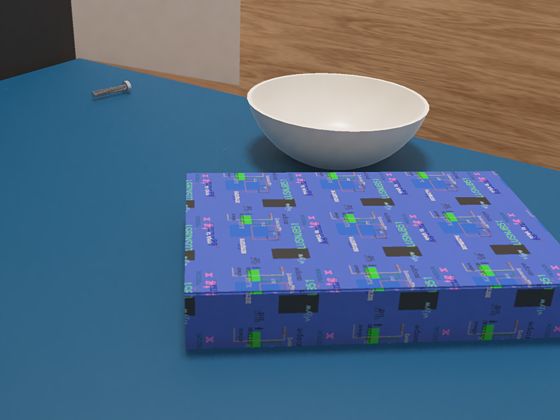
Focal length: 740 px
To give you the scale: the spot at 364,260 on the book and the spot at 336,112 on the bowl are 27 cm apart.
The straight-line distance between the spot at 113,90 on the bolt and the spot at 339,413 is 46 cm.
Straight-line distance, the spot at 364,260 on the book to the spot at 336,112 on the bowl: 27 cm.
